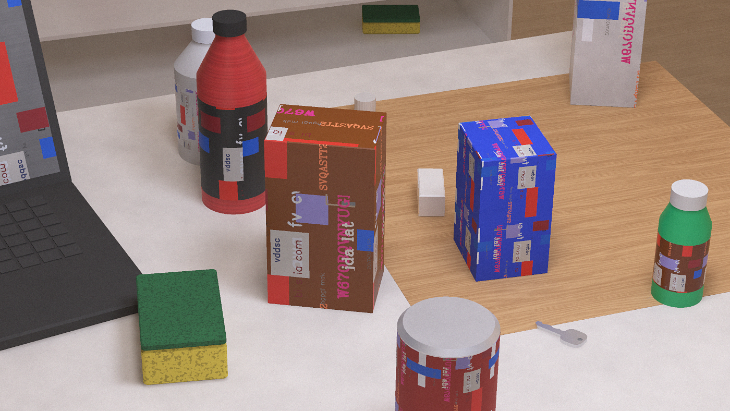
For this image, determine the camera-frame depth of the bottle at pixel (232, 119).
1.48 metres
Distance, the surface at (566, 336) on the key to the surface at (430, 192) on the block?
0.22 metres
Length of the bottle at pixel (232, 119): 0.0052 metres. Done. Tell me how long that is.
About 0.19 metres, going by the photo. Is 0.0052 metres a typo?
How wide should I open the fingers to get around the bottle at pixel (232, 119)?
0.06 metres
